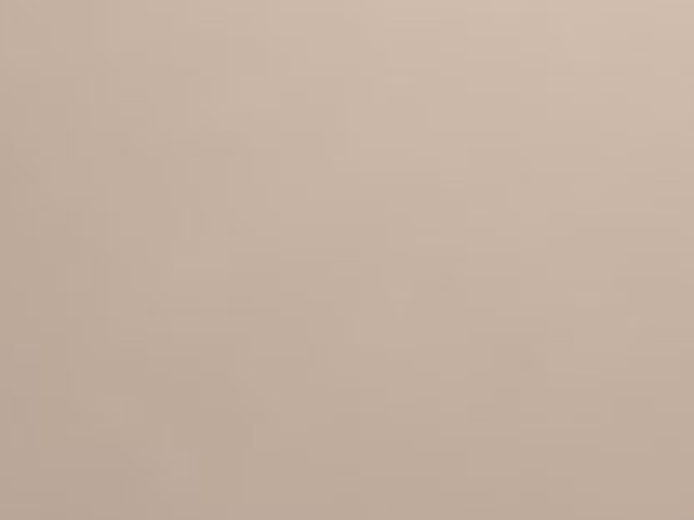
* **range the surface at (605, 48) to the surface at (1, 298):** 4 in
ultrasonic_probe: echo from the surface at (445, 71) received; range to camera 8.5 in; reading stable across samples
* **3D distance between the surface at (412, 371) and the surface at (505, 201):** 1.2 in
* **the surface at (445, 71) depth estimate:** 8.5 in
